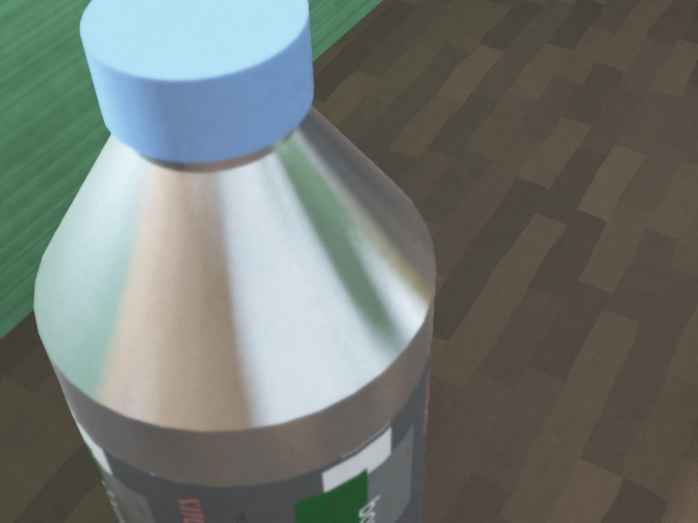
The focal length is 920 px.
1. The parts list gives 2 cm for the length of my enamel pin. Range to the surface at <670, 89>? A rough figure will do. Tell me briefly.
Estimated at 37 cm.
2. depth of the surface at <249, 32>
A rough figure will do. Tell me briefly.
That's 12 cm.
